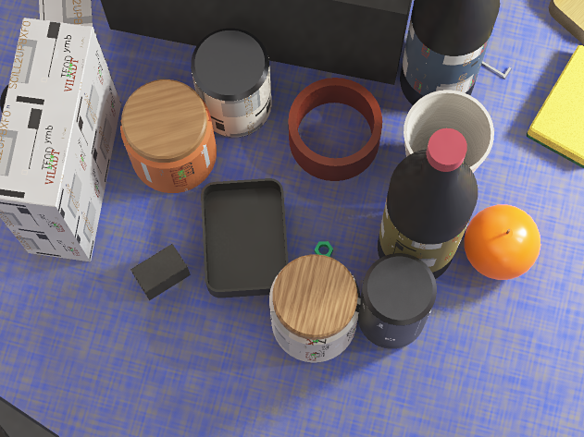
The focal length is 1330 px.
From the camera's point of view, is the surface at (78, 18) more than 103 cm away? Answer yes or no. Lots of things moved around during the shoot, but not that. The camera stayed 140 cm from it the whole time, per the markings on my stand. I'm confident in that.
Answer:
yes
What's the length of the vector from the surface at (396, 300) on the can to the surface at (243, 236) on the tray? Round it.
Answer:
The straight-line distance between the surface at (396, 300) on the can and the surface at (243, 236) on the tray is 21 cm.
